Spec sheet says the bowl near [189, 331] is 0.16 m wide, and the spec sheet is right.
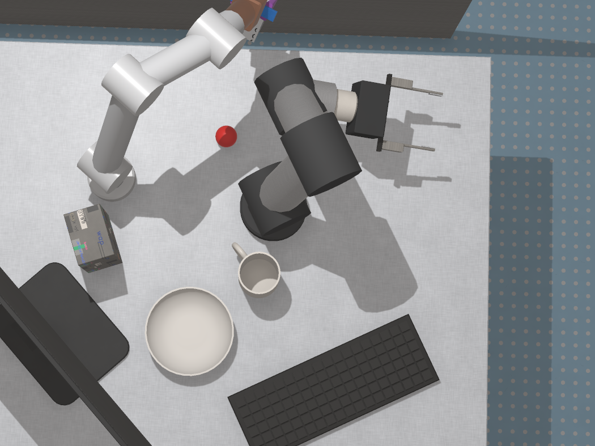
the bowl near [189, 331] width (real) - 0.16 m
